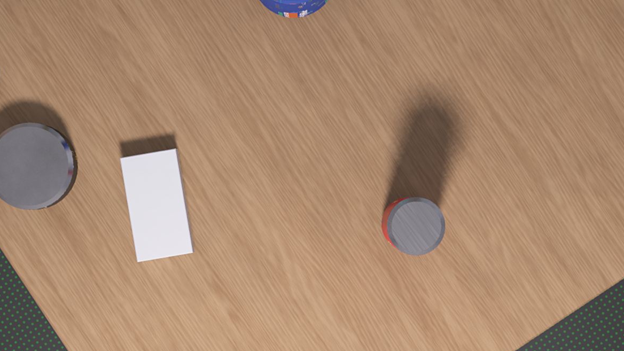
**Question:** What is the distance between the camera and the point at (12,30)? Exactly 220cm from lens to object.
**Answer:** 220cm.

